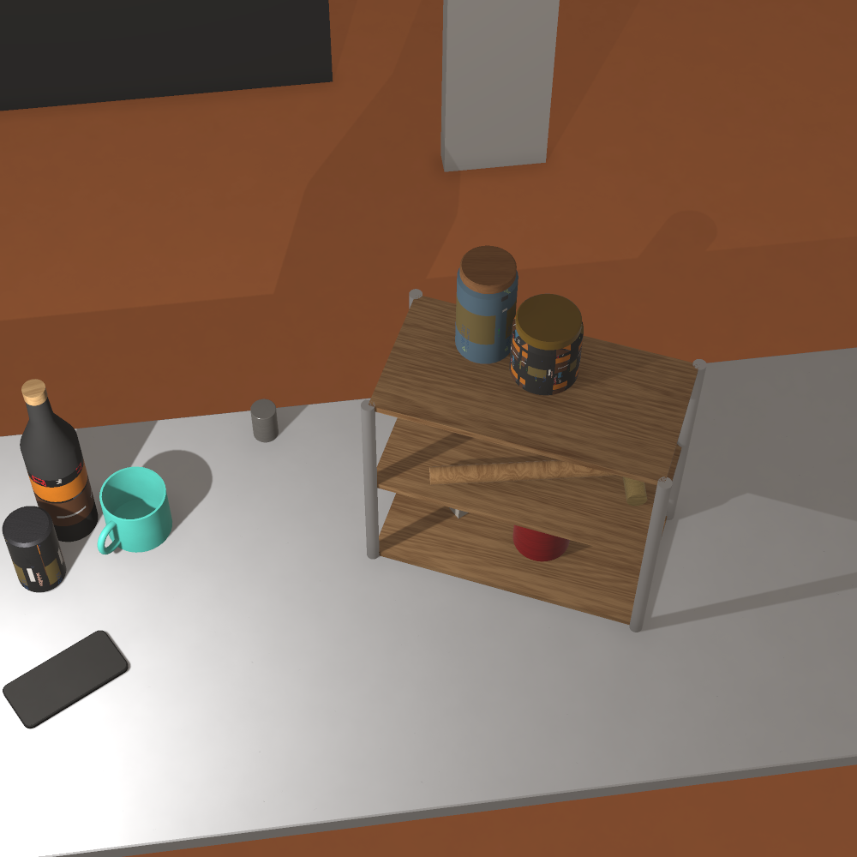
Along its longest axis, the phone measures 0.16 metres.
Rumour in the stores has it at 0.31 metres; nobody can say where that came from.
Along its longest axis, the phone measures 0.16 metres.
